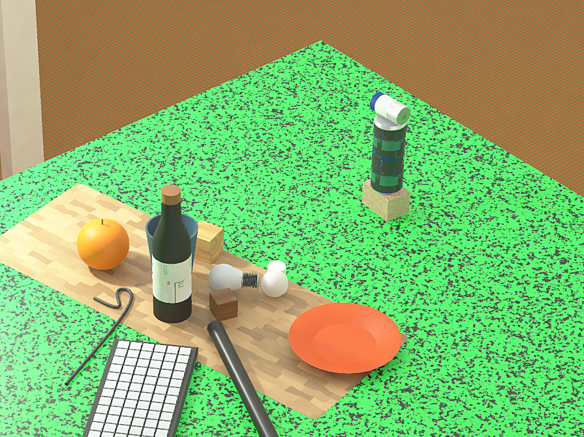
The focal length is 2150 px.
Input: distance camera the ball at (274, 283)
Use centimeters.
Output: 336
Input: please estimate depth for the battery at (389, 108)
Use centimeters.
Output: 346
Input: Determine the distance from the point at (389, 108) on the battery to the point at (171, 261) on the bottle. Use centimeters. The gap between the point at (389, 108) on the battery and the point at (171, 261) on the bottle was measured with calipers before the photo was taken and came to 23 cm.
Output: 23
